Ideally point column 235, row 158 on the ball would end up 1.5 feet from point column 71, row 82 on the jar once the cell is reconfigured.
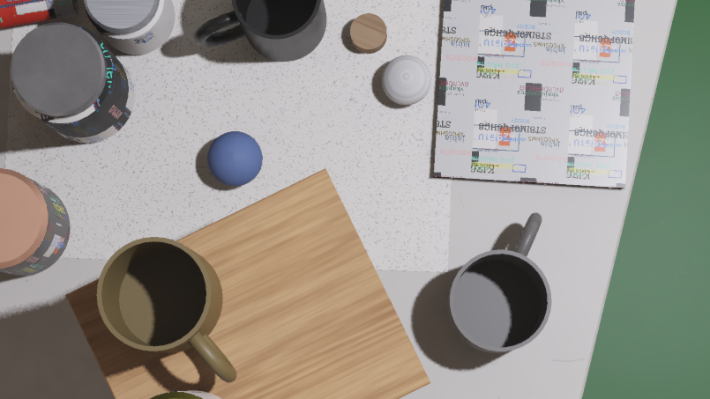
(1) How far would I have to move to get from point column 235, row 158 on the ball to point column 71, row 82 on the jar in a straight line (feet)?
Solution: about 0.5 feet
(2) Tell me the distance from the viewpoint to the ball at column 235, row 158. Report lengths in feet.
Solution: about 5.2 feet
